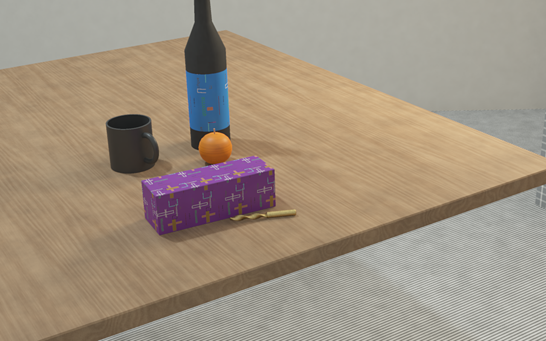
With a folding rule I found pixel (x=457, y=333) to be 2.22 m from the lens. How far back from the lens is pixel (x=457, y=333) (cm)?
222 cm.
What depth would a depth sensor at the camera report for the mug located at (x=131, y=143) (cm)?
123 cm.
